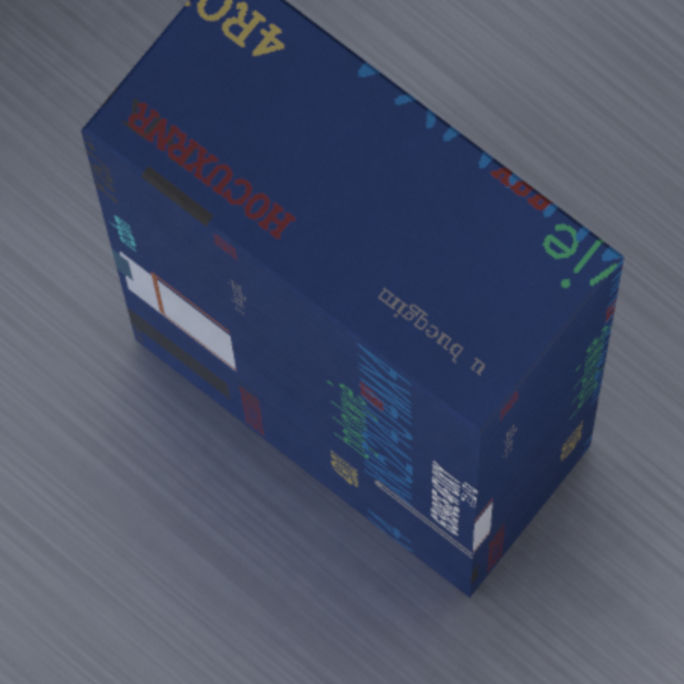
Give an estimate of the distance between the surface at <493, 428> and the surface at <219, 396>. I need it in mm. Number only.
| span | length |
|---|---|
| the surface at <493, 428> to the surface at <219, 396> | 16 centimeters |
160
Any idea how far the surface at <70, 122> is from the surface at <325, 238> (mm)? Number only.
187
